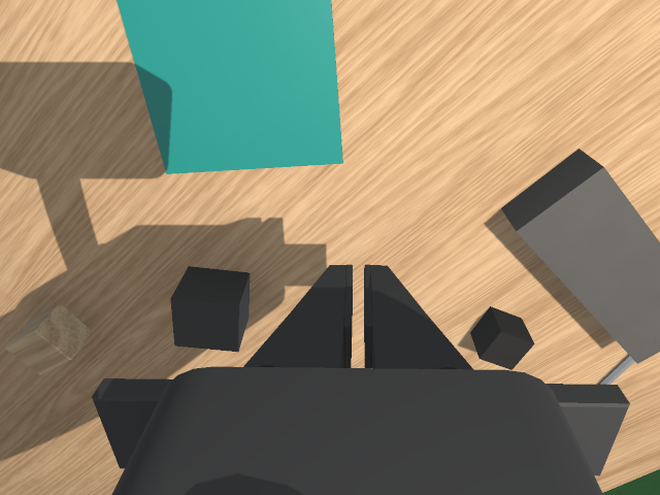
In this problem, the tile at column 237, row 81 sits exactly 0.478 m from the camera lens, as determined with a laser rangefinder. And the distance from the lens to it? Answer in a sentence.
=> Measured from the camera, the tile at column 237, row 81 is 0.478 m away.
